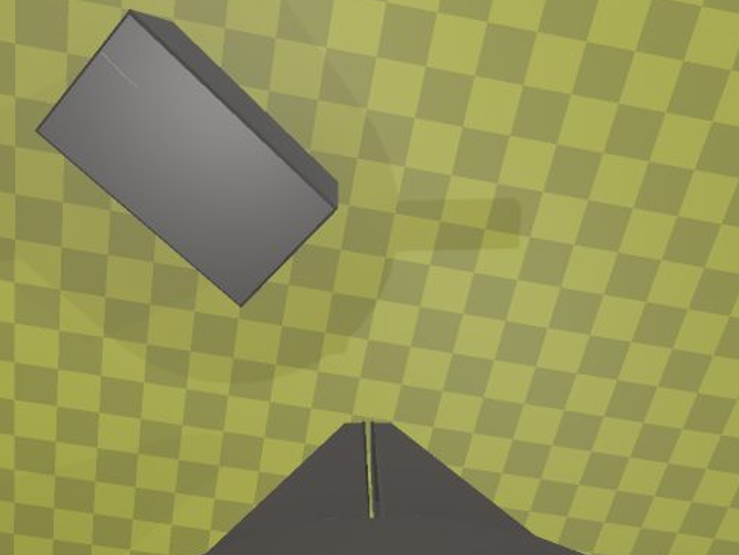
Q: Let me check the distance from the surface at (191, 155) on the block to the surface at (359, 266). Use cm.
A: 5.1
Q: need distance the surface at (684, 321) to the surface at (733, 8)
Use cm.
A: 6.8
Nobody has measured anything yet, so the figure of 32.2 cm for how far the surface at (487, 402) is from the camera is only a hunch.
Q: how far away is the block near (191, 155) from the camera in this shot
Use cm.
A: 10.4
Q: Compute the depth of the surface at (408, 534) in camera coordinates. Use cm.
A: 5.1
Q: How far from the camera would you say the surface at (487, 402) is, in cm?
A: 15.5
